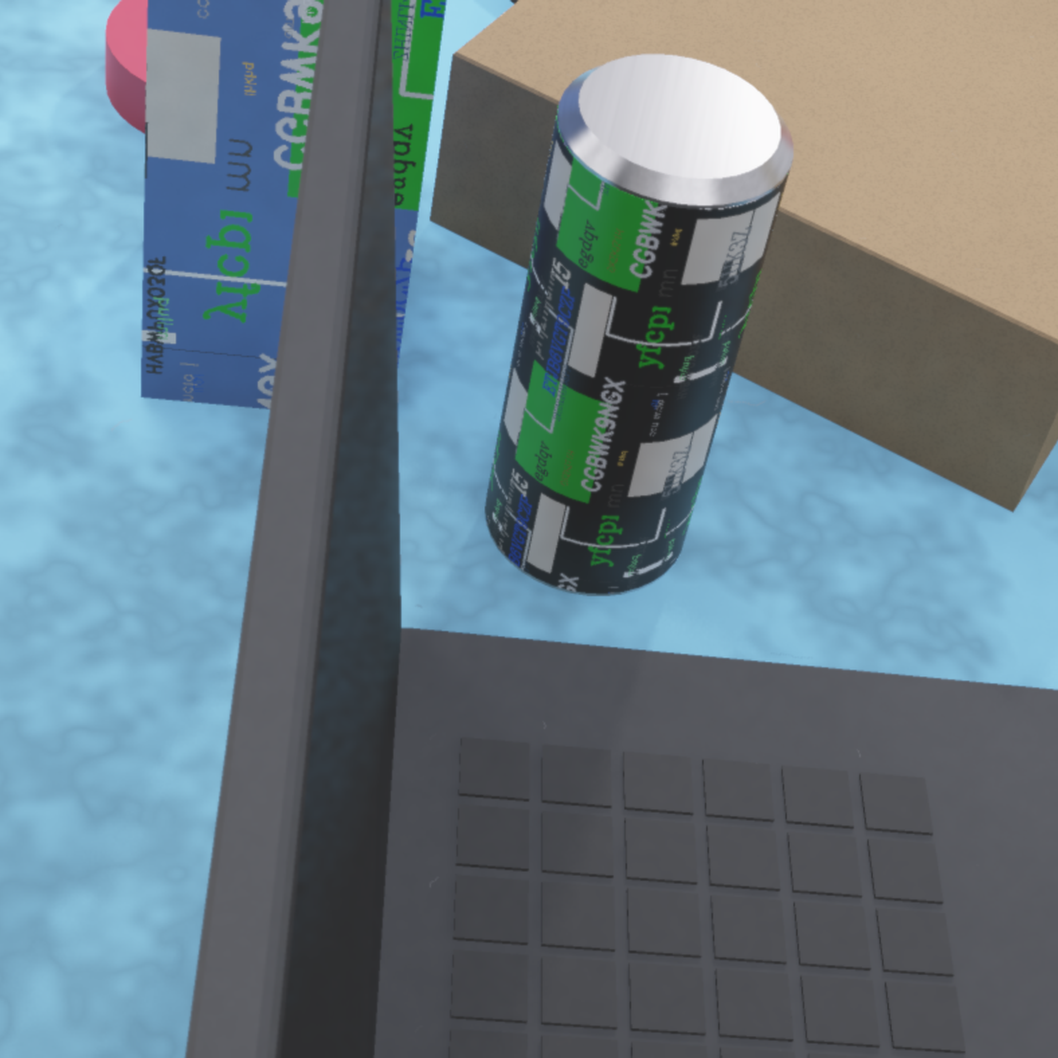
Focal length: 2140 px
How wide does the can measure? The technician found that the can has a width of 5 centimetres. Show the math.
True span = 5.0 cm, as given
So the width is 5.0 cm.
